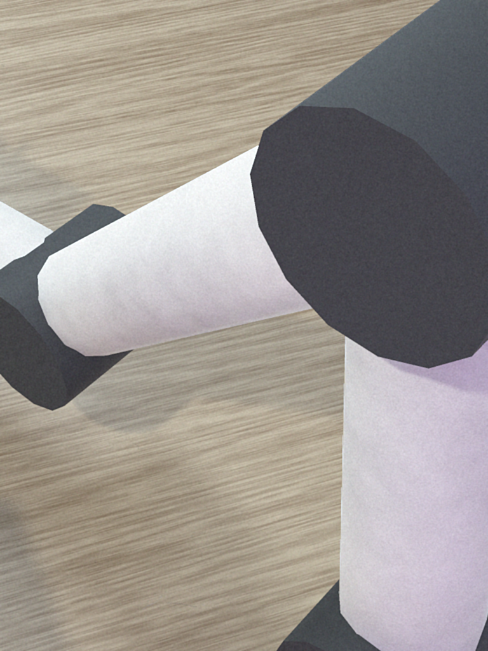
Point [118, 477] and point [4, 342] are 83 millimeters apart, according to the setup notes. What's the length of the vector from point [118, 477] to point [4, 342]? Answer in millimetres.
You said it's 83 millimeters.
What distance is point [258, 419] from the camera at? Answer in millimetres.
The depth is 506 millimeters.
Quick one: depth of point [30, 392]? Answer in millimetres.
That's 447 millimeters.
